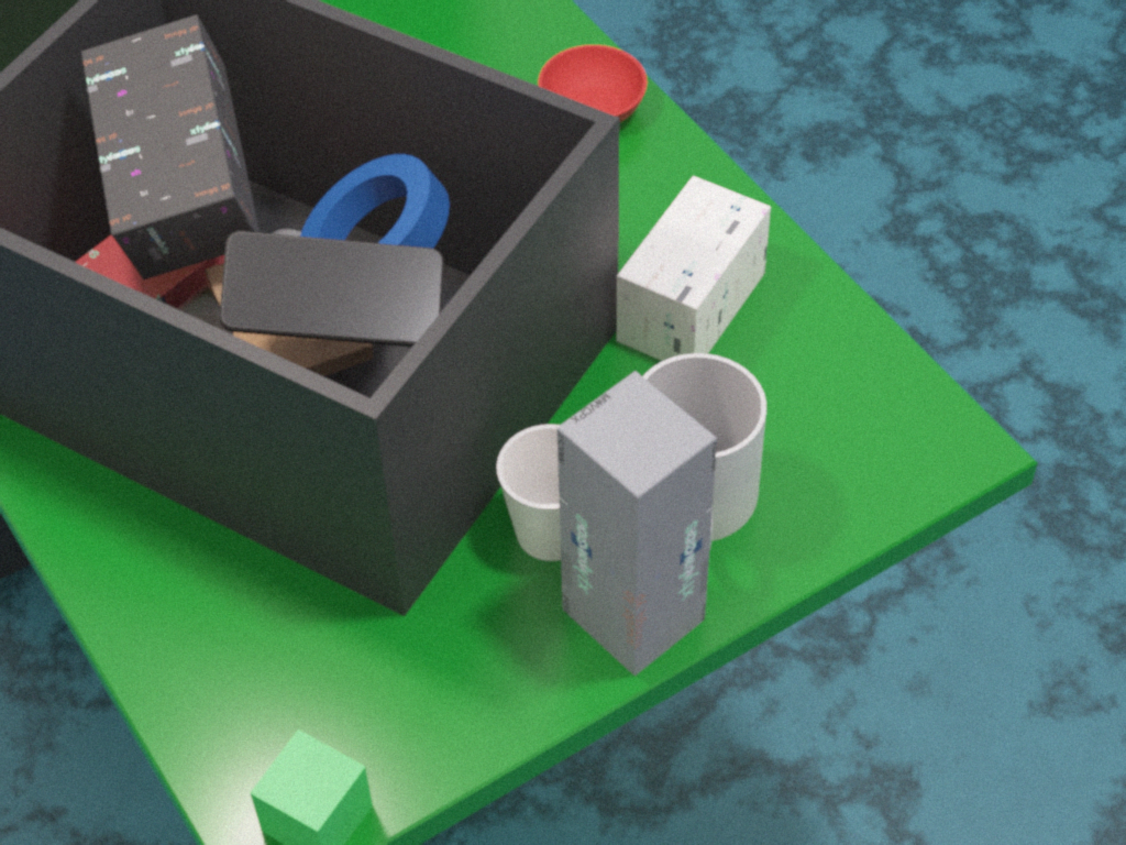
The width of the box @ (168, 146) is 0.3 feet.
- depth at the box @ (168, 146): 4.3 feet
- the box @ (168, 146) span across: 0.3 feet
